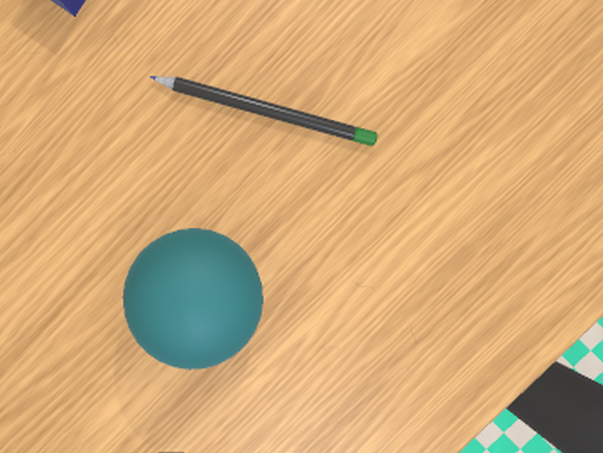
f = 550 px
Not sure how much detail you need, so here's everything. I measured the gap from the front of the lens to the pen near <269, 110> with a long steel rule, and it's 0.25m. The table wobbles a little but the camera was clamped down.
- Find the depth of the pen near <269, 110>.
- 0.25m
